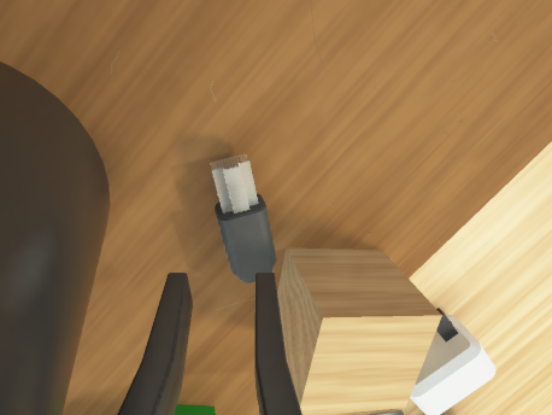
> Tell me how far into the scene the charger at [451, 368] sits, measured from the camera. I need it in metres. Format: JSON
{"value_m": 0.171}
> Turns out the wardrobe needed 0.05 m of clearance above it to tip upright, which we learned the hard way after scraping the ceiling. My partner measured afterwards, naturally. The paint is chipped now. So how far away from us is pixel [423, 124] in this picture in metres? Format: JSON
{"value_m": 0.148}
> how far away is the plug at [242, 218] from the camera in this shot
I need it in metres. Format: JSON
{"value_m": 0.129}
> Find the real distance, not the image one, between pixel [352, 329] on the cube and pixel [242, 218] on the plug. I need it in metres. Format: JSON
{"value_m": 0.046}
